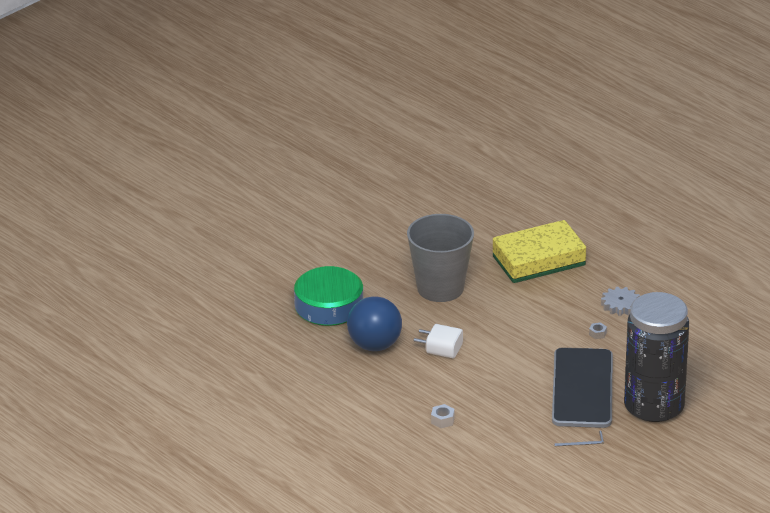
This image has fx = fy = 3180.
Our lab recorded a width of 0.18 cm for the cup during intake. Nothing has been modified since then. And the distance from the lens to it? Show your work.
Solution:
0.18 cm can't be right, so I'll go by the picture.
Physical span ~ 7.1 cm
Edge pixels: (412, 257), (469, 257)
Span in pixels = 469 - 412 = 57 px
Distance = focal length * physical span / span in pixels = 3180 * 7.1 / 57 = 396.1 cm
